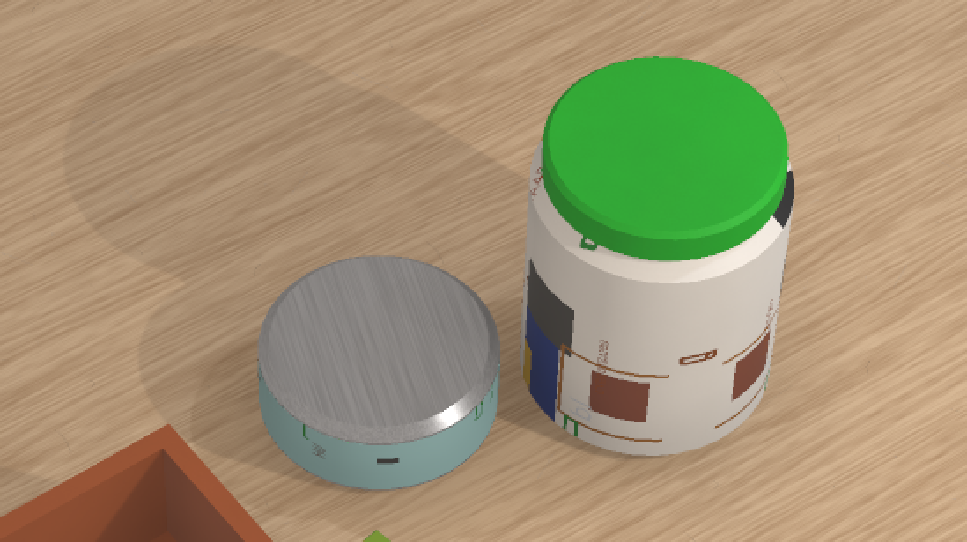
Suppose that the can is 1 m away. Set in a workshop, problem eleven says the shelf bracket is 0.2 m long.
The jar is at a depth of 1 m.
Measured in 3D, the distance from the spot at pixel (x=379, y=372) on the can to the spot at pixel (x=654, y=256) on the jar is 0.1 m.
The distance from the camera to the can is 1 m.
